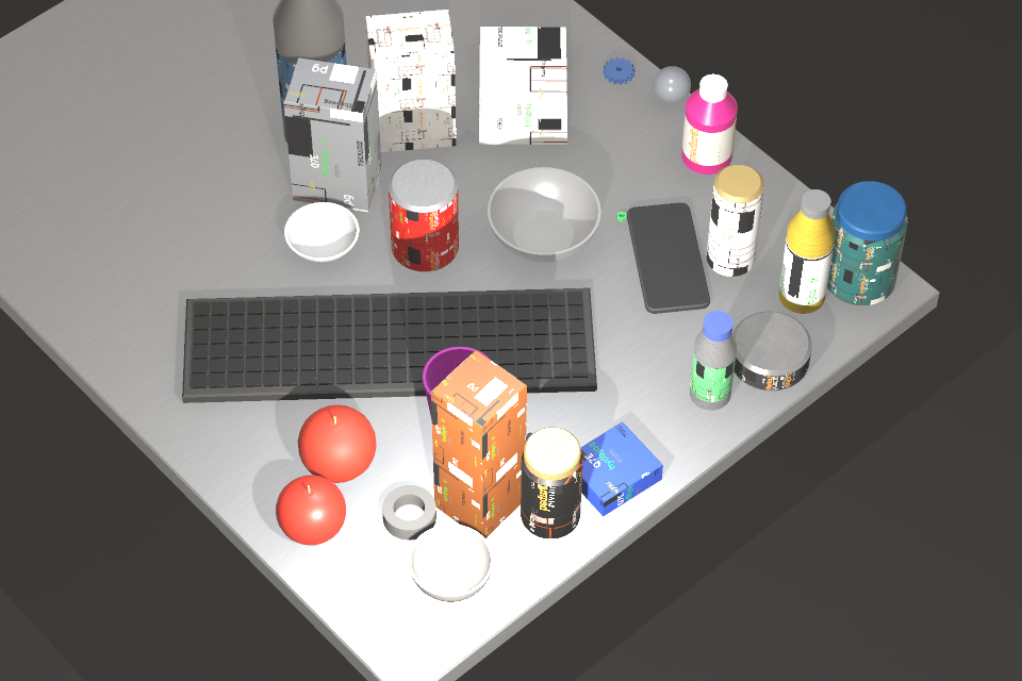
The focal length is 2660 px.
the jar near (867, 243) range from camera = 278 cm
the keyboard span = 43 cm
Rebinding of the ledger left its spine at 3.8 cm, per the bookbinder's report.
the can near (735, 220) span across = 5 cm
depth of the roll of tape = 270 cm
